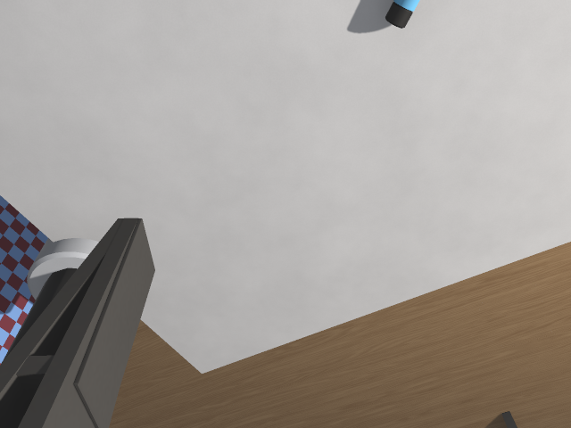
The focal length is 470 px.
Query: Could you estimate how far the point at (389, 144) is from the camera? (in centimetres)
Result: 34.1 centimeters.
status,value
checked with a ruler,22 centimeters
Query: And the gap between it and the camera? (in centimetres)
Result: 22 centimeters.
